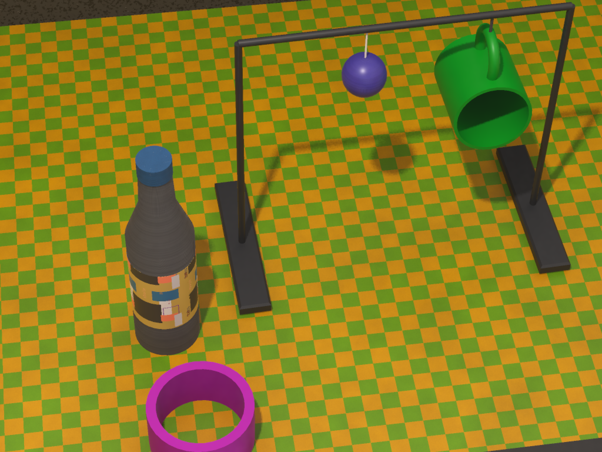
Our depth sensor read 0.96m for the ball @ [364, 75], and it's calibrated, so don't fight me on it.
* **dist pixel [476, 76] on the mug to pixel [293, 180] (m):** 0.2
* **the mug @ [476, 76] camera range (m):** 0.98
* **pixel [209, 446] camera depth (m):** 0.94
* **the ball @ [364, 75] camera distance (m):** 0.96
